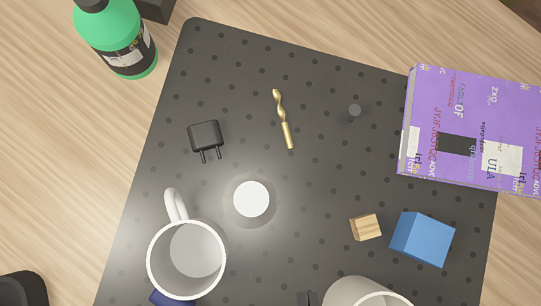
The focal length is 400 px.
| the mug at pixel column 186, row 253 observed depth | 459 millimeters |
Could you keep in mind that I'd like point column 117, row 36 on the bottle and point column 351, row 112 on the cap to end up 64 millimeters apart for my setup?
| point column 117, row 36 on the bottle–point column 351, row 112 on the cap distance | 268 millimeters |
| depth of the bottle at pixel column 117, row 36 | 383 millimeters |
